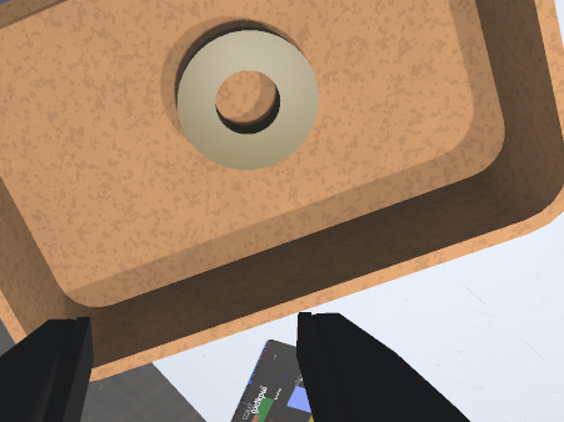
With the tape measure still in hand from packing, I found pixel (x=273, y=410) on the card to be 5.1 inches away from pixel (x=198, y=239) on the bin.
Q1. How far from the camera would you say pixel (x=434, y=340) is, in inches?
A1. 16.2 inches

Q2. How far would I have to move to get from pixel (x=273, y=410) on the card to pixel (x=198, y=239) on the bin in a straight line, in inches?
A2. 5.1 inches

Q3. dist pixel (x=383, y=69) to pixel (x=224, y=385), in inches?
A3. 8.4 inches

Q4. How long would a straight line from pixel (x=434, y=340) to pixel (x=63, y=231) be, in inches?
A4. 9.2 inches

